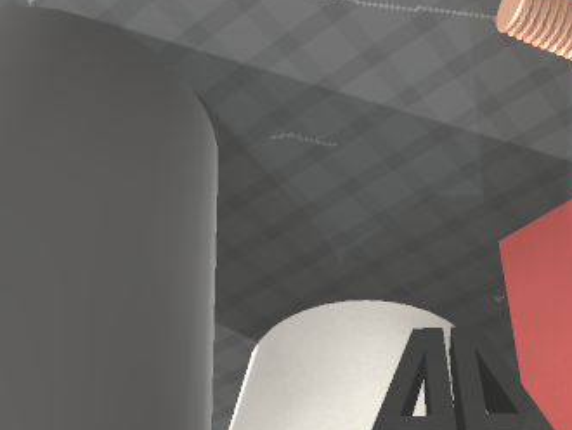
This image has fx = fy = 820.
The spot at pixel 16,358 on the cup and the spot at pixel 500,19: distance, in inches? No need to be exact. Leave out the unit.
3
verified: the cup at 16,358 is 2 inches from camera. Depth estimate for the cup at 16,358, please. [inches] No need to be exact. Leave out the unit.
2
